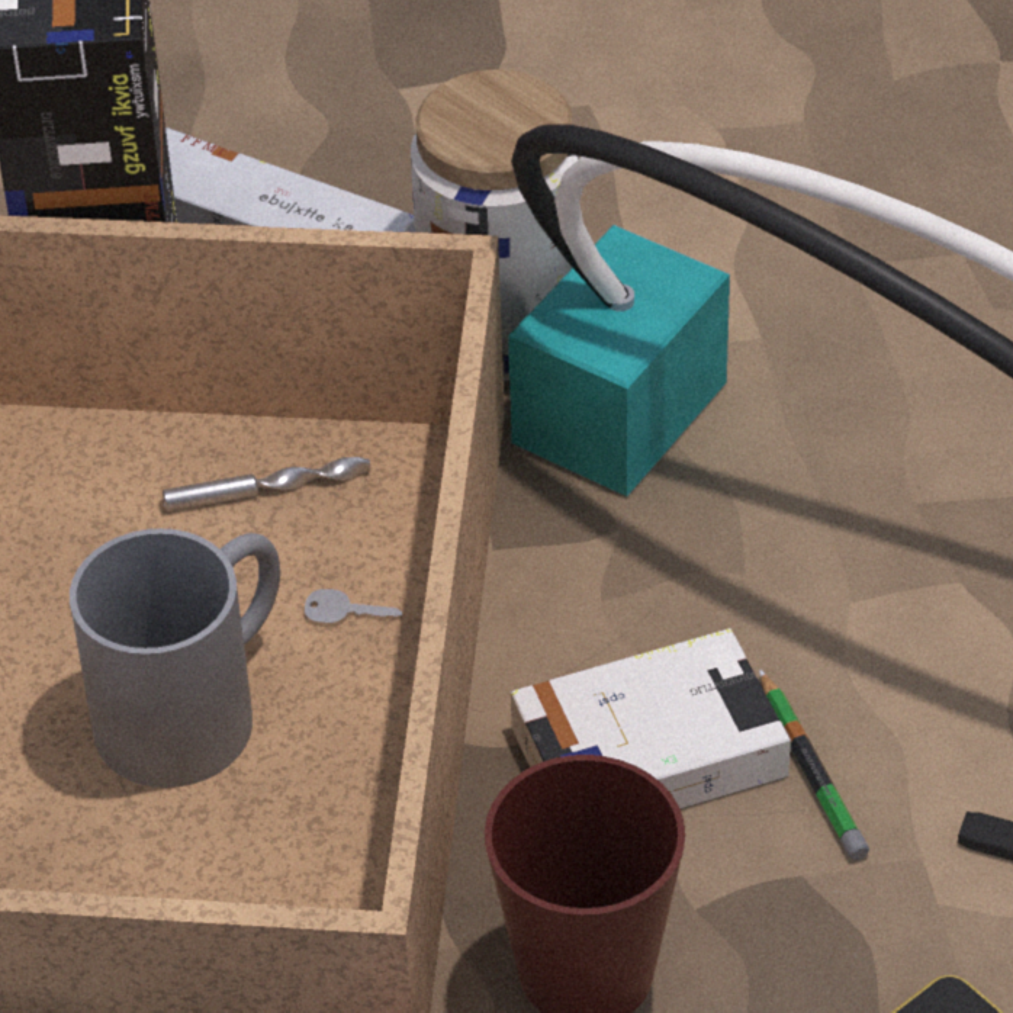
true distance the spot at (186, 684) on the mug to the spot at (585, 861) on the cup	0.19 m
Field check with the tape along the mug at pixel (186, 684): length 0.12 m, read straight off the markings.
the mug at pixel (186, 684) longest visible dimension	0.12 m
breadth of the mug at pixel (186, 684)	0.08 m
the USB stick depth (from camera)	1.54 m
